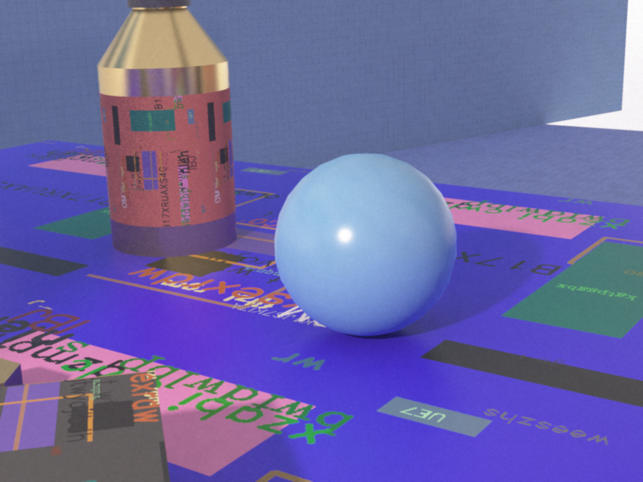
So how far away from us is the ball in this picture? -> Approx. 12.7 inches.
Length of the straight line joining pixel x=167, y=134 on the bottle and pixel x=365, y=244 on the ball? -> Approx. 6.4 inches.
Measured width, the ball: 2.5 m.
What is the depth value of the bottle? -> Approx. 17.7 inches.
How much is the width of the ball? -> It looks closer to 2.5 inches, so I'd double-check that 2.5 m.
